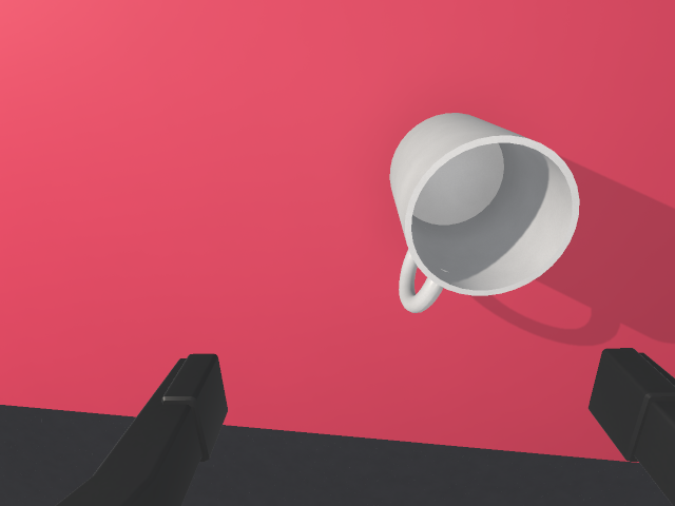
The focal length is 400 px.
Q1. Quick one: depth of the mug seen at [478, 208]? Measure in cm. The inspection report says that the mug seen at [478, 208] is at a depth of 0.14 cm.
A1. Roughly 27.3 cm. The 0.14 cm figure must have the wrong number or unit.

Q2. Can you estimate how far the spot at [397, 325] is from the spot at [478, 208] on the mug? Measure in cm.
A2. 11.2 cm.

